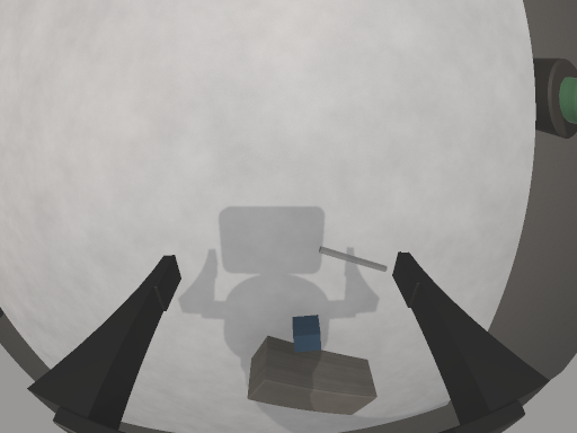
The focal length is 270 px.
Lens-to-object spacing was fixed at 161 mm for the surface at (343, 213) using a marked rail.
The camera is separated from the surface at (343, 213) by 161 mm.
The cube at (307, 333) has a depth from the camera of 181 mm.
